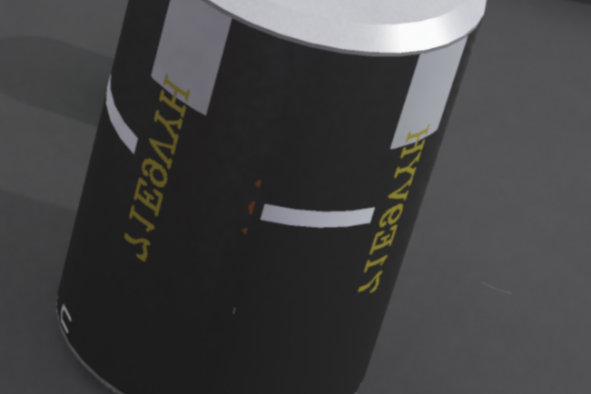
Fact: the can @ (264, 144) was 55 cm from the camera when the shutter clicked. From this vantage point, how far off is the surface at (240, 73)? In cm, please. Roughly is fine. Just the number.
54

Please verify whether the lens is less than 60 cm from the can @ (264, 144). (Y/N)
Y

